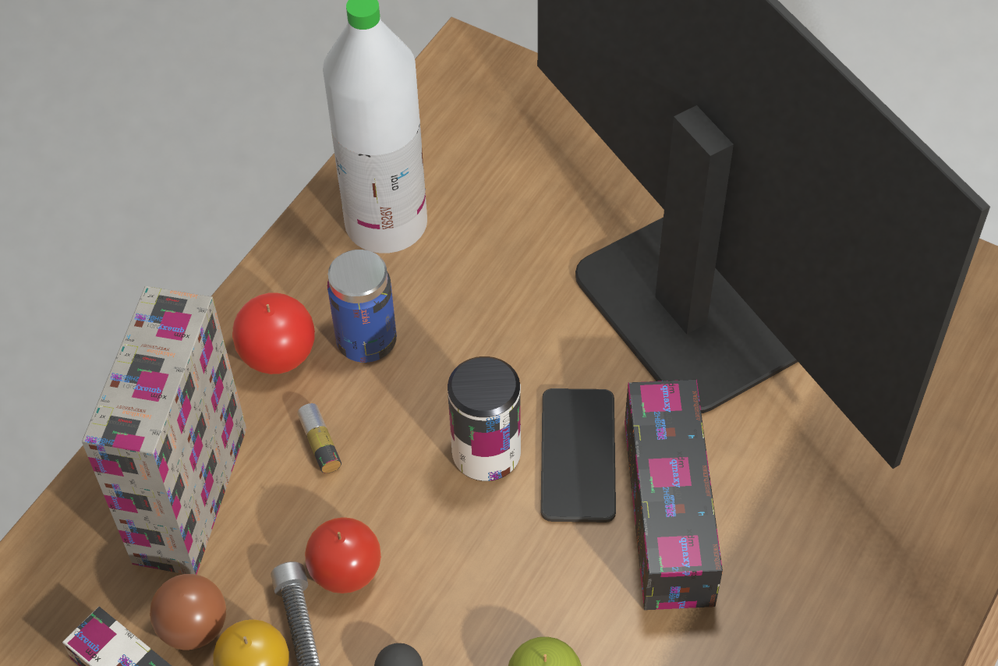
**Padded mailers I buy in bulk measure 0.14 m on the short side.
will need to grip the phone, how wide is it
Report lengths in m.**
0.07

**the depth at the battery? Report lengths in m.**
1.61

